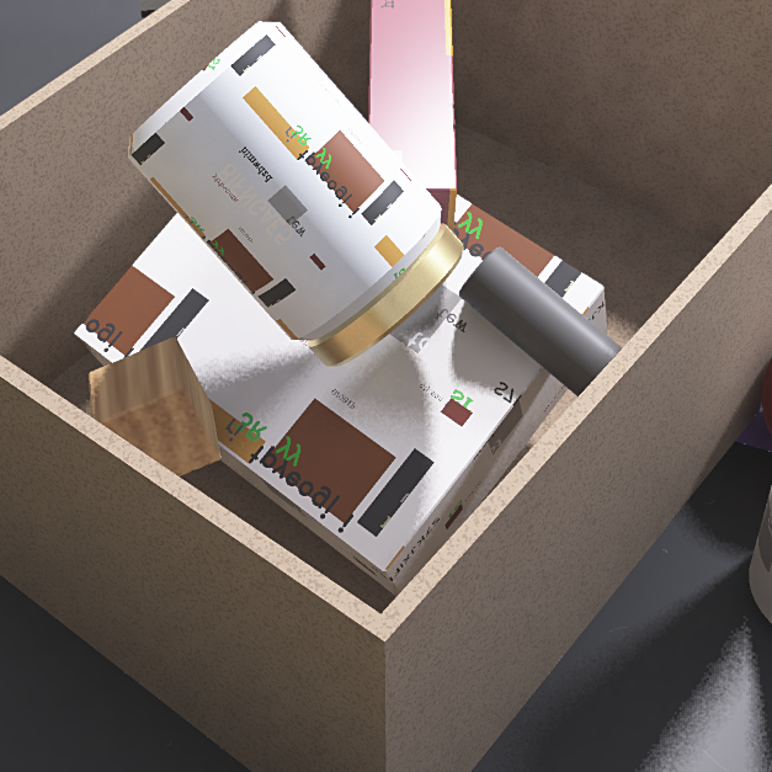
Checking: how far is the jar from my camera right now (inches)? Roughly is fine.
About 24in
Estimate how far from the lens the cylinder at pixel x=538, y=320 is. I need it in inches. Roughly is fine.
About 26in
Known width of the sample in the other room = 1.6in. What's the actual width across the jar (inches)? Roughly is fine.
About 3in
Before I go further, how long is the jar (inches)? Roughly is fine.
About 5in
